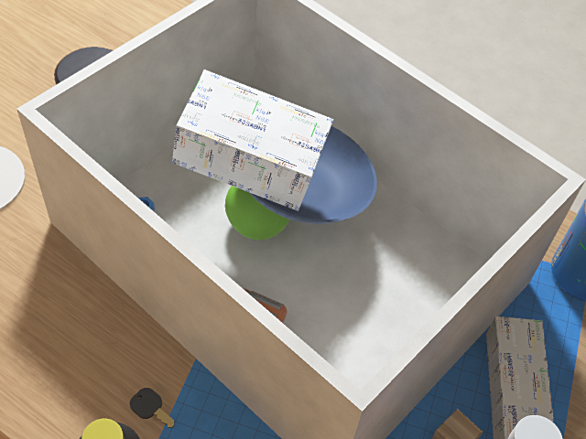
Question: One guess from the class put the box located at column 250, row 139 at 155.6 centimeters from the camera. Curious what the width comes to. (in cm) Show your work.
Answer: Depth ~ 72.2 cm
Edge pixels: (183, 114), (316, 165)
Size in pixels = sqrt((316 - 183)**2 + (165 - 114)**2) = 142 px
Focal length ~ 840 px
Real size = depth * size in pixels / focal length = 72.2 * 142 / 840 = 12.2 cm
